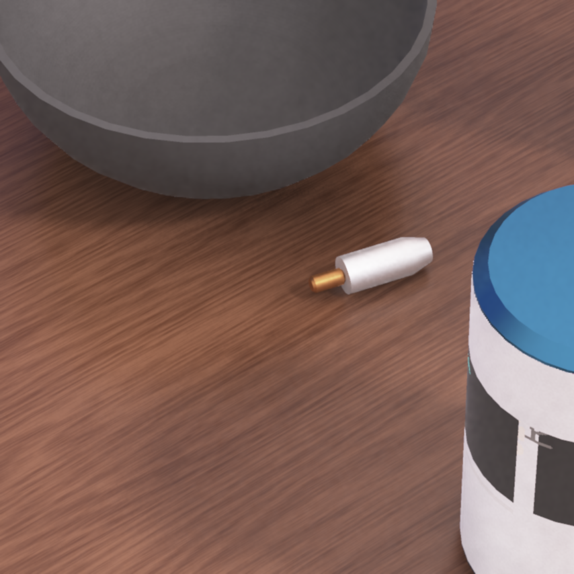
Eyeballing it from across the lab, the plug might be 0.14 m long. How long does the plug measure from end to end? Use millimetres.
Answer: 41 mm
